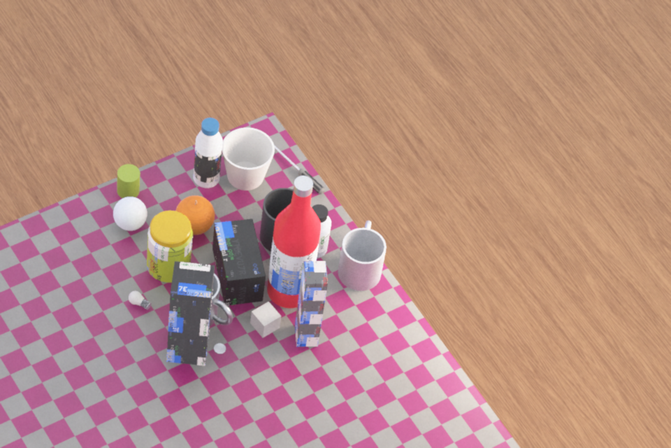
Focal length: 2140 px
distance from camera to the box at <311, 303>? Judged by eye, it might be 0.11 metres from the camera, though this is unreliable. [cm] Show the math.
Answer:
Physical span: about 4.3 cm
Opposite edges: (298, 301), (324, 305)
Span in pixels = sqrt((324 - 298)^2 + (305 - 301)^2) = 26 px
Depth = focal length * physical span / span in pixels = 2140 * 4.3 / 26 = 353.9 cm
